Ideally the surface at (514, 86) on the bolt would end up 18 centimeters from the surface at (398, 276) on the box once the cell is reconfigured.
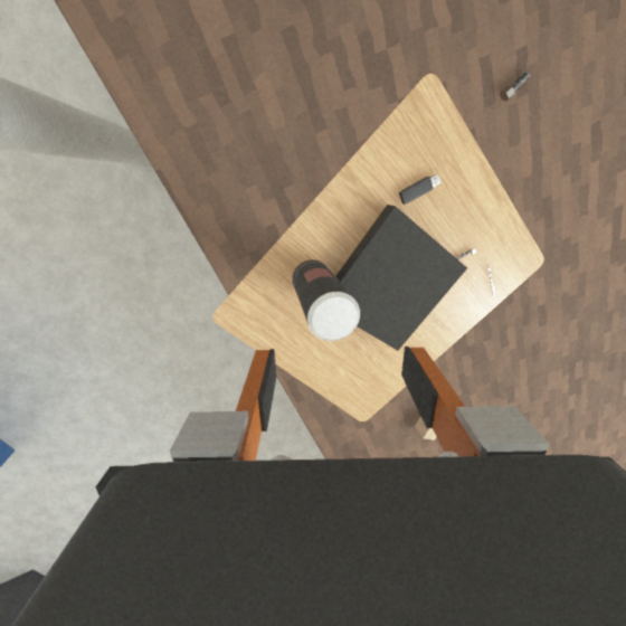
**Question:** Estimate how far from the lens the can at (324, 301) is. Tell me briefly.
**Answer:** 28 centimeters.

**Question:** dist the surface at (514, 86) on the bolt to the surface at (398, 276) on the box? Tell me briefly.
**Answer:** I'd say 25 centimeters.

